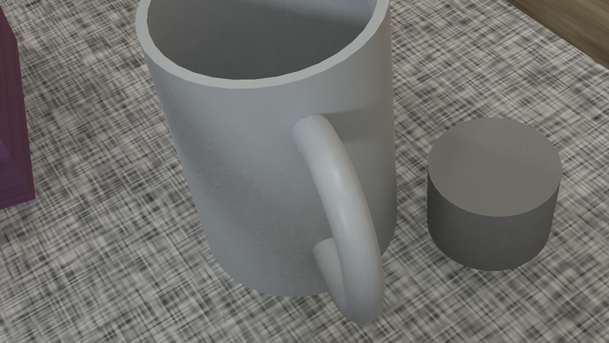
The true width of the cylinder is 4 centimeters.
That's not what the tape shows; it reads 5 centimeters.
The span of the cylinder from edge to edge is 5 centimeters.
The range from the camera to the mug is 26 centimeters.
